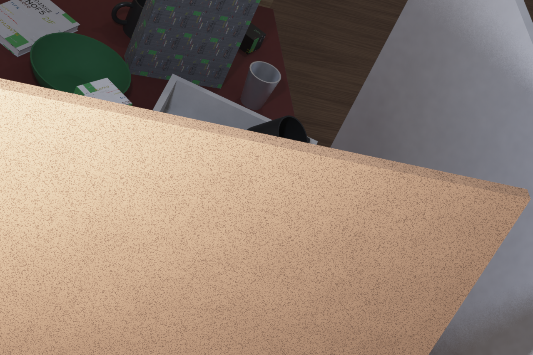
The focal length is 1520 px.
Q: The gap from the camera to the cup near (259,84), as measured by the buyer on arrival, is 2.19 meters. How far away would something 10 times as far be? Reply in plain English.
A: That would be 21.9 meters.
